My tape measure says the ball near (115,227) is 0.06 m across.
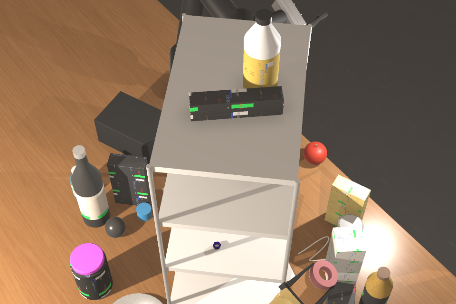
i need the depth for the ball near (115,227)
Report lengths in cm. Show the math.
Real span = 6.0 cm (your figure)
Edge pixels: (105, 227), (126, 227)
Span in pixels = 126 - 105 = 21 px
Focal length: about 710 px
Depth = focal length * real span / span in pixels = 710 * 6.0 / 21 = 202.9 cm
